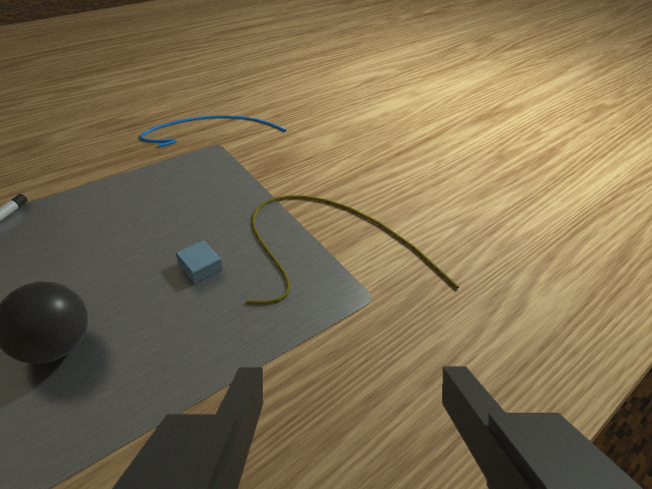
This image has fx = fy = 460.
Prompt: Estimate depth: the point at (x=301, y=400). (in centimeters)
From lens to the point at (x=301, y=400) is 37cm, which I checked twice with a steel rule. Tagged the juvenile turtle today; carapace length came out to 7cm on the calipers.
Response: 37

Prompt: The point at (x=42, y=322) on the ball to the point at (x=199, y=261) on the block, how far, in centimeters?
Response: 14.5

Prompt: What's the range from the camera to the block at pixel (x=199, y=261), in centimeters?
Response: 45.1

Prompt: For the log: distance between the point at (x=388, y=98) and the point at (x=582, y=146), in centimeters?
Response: 30.6

